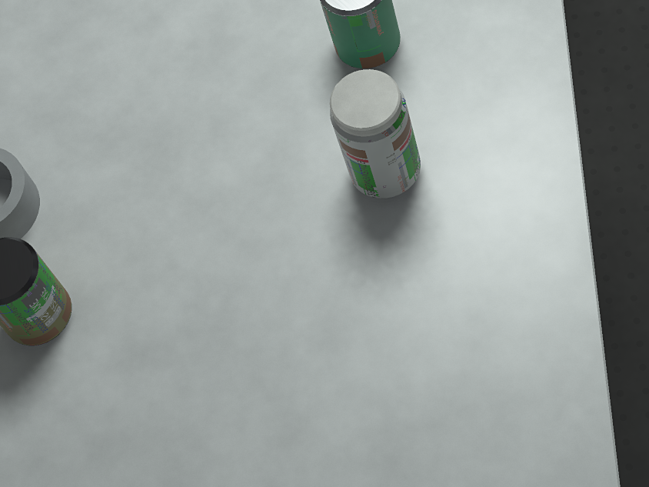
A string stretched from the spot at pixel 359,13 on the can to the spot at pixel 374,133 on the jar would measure 0.16 meters.
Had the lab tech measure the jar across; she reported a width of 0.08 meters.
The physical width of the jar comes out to 0.08 meters.
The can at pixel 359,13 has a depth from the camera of 1.74 meters.
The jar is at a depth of 1.63 meters.
